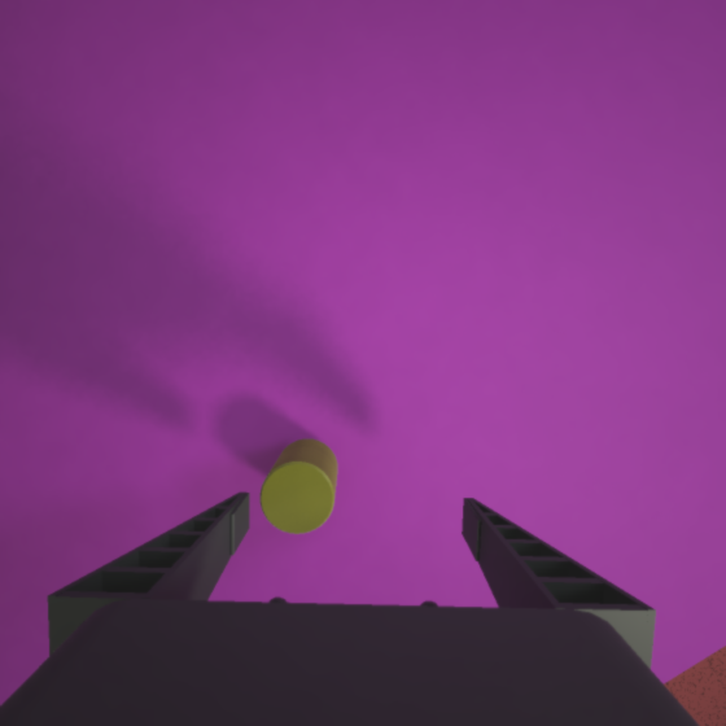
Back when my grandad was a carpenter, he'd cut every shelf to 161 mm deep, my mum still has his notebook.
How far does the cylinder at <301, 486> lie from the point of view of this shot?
161 mm

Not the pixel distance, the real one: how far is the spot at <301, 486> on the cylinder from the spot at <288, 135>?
186 mm

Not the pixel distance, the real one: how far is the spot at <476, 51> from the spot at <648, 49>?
97 mm

